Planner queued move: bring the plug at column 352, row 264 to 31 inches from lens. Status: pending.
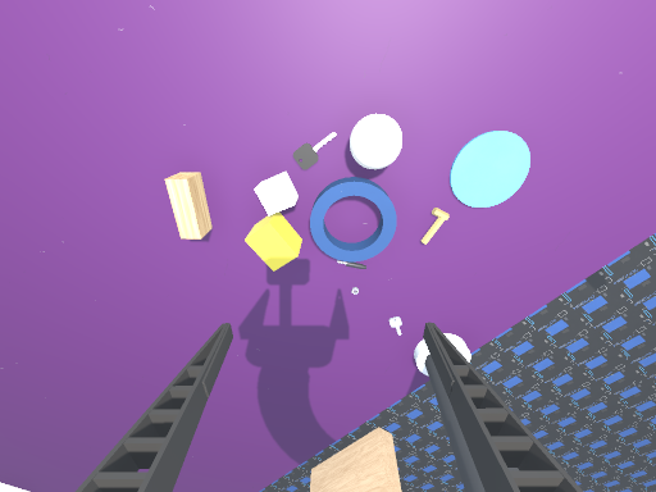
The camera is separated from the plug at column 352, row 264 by 15.5 inches.
